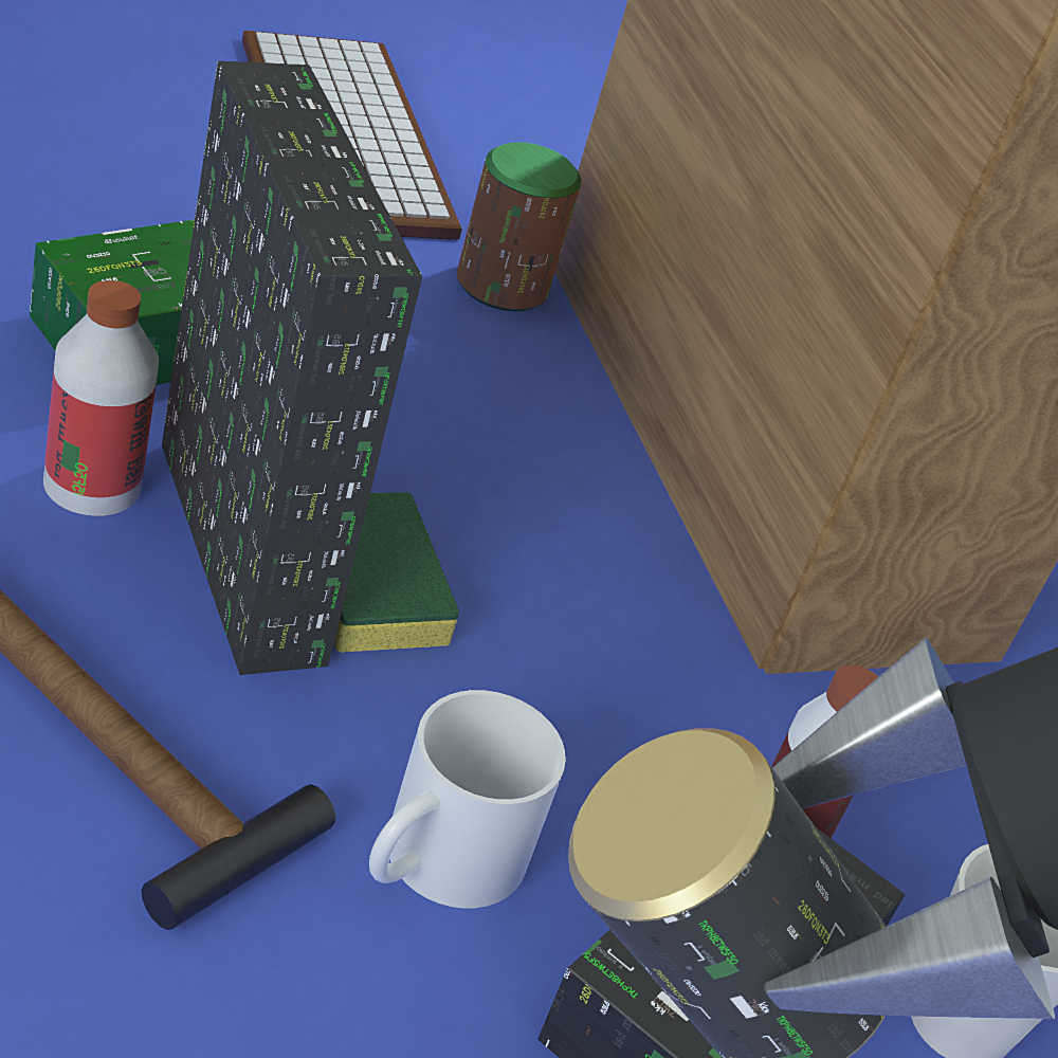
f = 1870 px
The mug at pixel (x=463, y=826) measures 7.6 cm across.
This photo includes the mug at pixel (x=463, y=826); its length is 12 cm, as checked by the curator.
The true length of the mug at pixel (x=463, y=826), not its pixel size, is 12 cm.
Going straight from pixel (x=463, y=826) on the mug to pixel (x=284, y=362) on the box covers 26.8 cm.
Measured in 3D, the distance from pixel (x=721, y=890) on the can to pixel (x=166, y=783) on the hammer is 50.2 cm.
